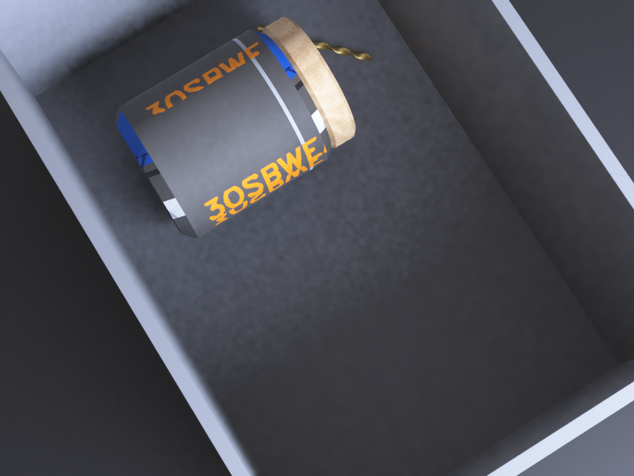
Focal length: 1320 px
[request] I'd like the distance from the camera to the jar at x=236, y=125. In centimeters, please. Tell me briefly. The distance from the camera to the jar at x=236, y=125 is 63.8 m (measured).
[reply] 63.8 m can't be right. It looks like about 63.8 centimeters.
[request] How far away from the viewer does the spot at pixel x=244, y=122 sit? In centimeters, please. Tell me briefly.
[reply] Close to 63.8 centimeters.
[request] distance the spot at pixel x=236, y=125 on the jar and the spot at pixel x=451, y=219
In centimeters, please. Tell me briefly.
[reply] Looks like 13.8 centimeters.
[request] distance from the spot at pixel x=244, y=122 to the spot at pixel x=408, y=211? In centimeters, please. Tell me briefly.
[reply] Approximately 11.7 centimeters.
